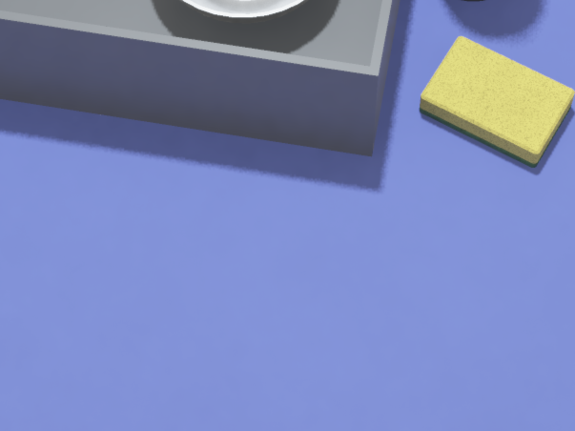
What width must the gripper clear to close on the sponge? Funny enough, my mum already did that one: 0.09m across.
0.09m.

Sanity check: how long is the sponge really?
Approx. 0.14m.

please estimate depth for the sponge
Approx. 1.85m.

